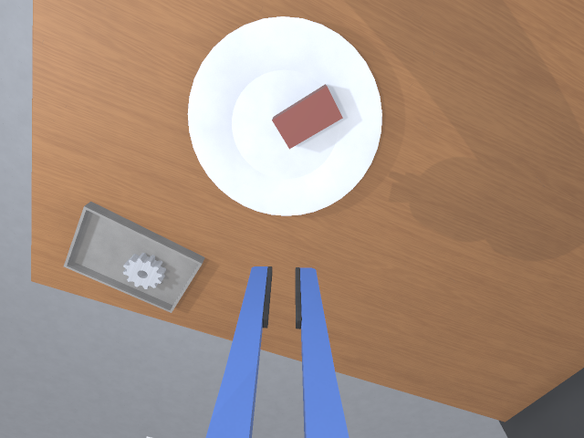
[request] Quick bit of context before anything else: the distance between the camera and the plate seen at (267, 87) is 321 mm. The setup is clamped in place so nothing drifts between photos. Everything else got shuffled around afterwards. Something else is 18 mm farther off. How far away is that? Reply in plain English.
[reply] That comes to 339 mm.
